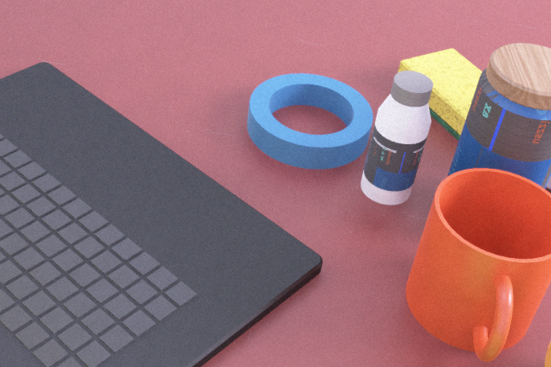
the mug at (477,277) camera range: 543 mm
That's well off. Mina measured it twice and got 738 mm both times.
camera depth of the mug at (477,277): 738 mm
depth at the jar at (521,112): 799 mm
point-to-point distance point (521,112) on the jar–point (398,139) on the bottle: 134 mm
